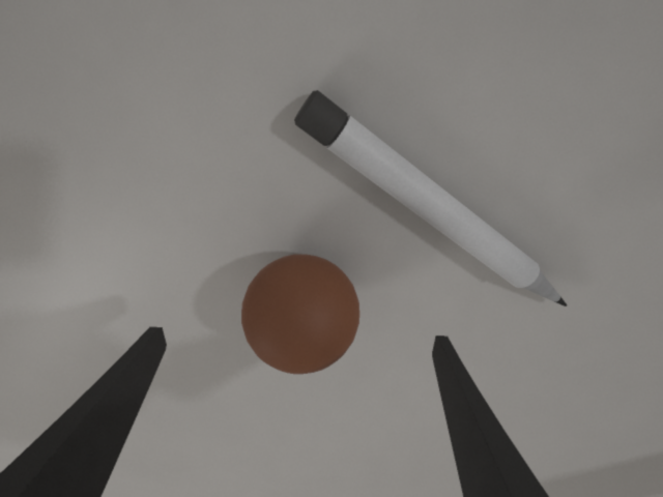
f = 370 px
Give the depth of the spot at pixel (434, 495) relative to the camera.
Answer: Roughly 10.9 inches.
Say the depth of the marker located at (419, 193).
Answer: It's 4.5 inches away.
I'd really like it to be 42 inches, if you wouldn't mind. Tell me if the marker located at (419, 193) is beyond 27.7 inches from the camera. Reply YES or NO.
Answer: NO
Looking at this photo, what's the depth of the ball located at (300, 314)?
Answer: Around 4.5 inches.
